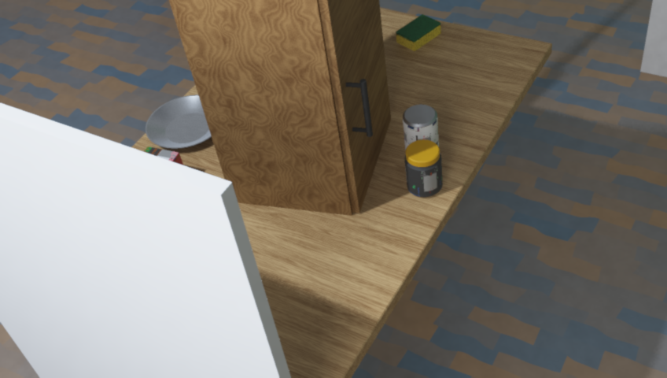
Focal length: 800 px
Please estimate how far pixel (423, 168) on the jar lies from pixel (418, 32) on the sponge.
51cm.
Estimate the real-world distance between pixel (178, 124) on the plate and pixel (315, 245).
50cm.
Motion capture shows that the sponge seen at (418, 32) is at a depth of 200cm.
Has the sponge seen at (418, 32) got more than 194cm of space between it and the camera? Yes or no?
Yes.
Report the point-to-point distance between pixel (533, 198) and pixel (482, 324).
57cm.
